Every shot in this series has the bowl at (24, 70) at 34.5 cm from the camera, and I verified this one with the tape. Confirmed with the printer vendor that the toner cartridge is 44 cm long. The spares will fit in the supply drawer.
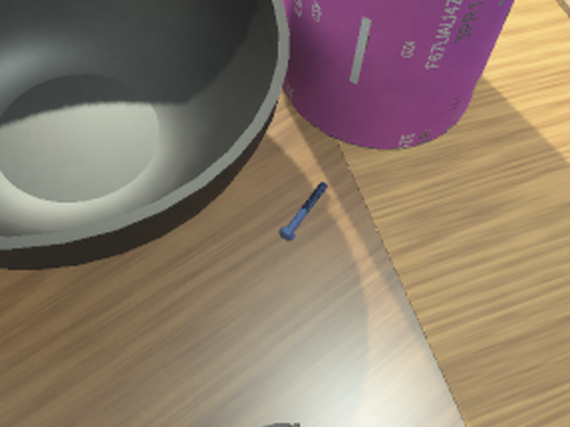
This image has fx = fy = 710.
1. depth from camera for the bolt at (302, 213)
31.8 cm
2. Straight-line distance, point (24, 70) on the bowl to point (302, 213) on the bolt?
14.8 cm
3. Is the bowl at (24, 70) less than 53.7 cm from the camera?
yes
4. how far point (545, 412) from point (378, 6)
17.4 cm
